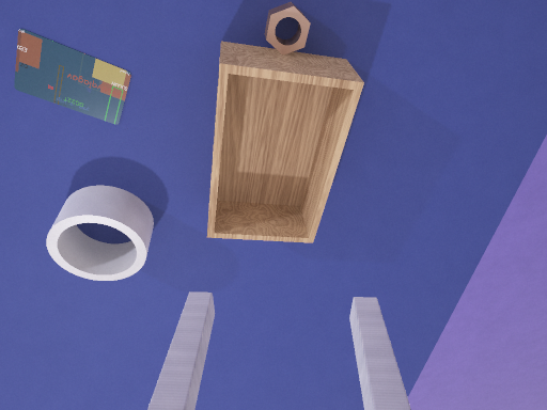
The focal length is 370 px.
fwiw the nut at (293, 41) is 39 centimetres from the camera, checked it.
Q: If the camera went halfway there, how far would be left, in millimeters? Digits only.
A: 195
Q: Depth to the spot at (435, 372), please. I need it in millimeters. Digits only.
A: 2765
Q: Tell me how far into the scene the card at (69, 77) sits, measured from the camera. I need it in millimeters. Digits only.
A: 404
